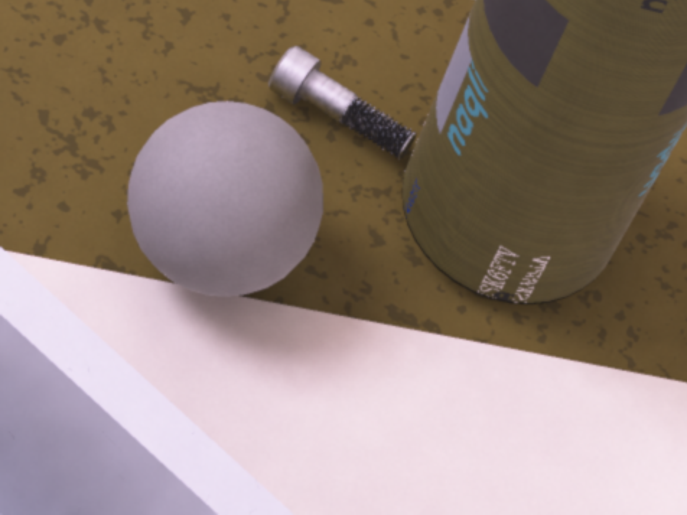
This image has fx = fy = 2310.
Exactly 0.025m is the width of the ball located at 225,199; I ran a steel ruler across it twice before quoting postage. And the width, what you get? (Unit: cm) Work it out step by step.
Real size ≈ 2.5 cm, as given
Answer: 2.5 cm
